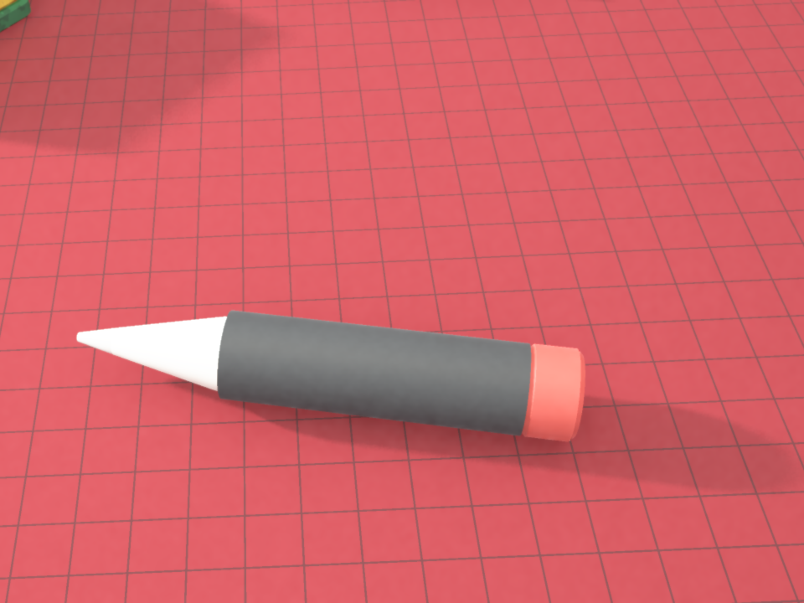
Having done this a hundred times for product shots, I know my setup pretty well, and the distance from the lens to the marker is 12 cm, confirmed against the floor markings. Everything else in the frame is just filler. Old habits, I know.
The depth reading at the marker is 12 cm.
